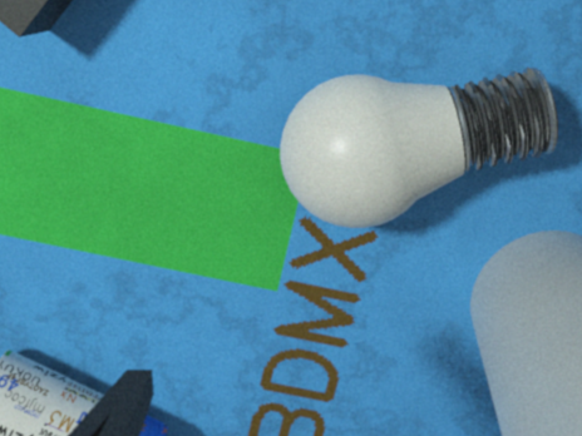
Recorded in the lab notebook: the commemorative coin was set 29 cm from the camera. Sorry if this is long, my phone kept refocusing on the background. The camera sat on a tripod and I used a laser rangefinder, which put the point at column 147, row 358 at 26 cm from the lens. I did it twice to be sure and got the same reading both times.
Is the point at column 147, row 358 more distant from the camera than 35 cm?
no
